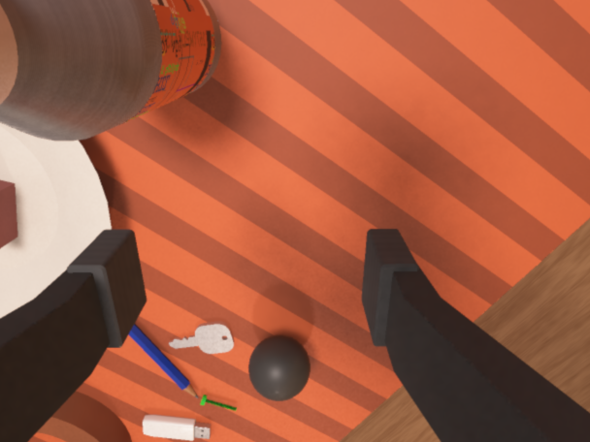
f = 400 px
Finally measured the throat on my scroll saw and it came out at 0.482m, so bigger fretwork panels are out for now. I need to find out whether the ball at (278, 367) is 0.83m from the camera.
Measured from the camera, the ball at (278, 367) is 0.238m away.
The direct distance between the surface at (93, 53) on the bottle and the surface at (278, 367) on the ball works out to 0.196m.
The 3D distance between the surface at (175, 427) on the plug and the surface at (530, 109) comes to 0.316m.
